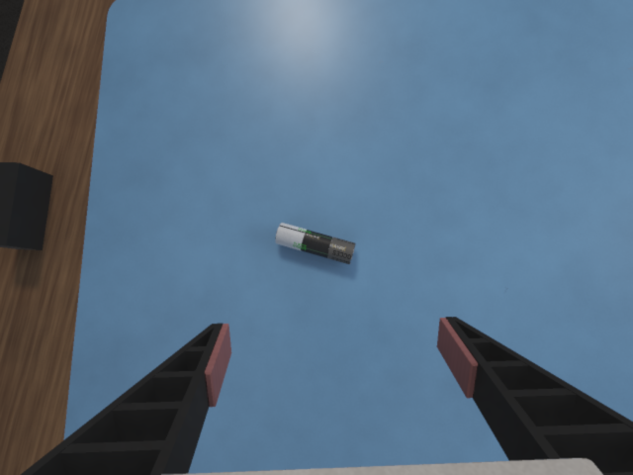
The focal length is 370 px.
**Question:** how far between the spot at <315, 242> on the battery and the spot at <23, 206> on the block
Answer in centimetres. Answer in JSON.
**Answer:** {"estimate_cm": 19.8}

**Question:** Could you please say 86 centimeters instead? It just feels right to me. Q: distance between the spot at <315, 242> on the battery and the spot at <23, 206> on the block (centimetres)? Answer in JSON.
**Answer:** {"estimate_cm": 19.8}

